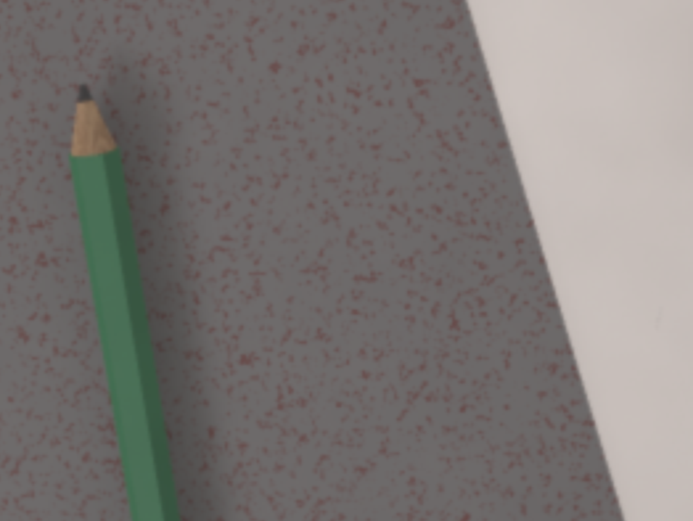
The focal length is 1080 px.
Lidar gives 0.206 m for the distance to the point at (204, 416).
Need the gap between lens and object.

0.206 m

